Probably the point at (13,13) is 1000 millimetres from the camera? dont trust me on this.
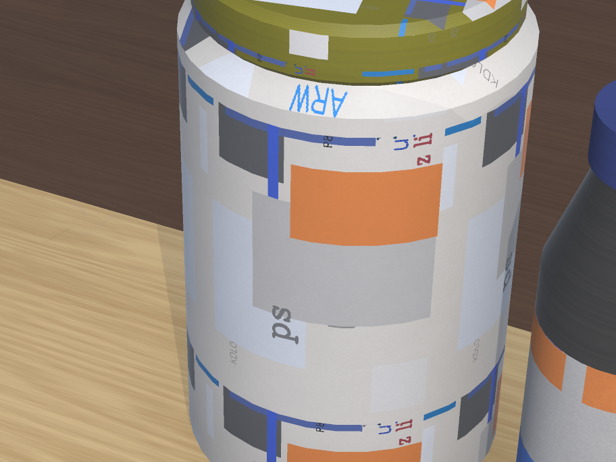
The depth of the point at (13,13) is 2388 millimetres.
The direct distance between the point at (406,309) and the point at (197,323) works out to 60 millimetres.
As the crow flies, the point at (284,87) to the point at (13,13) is 2075 millimetres.
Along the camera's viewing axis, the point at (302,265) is 394 millimetres out.
